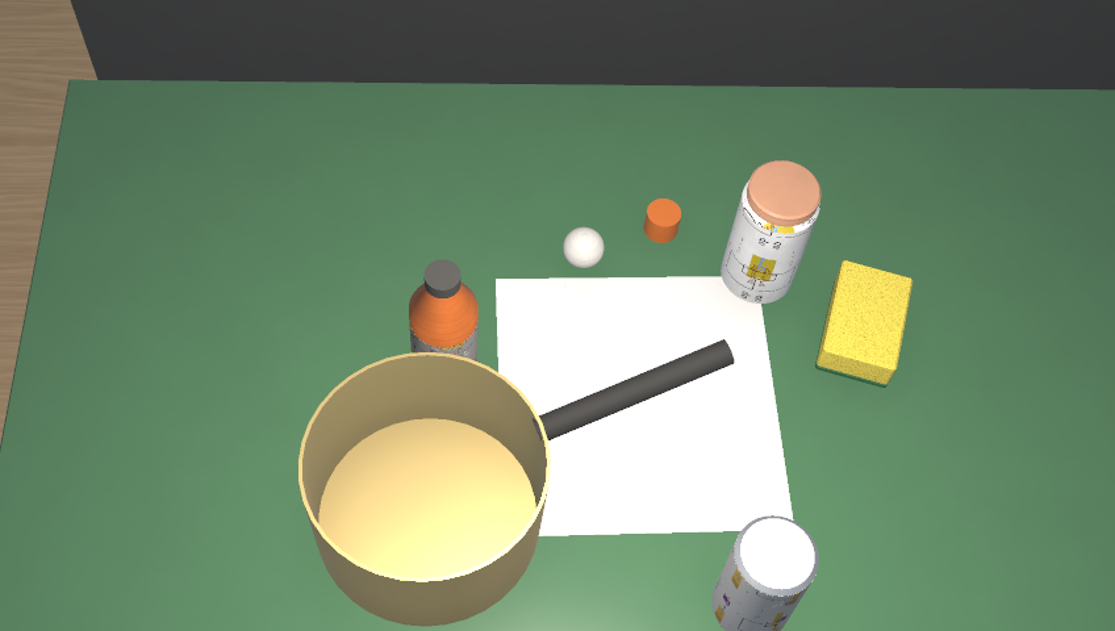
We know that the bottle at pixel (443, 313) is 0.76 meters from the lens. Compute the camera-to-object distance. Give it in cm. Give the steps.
Depth = 76.0 cm, as given
Answer: 76.0 cm
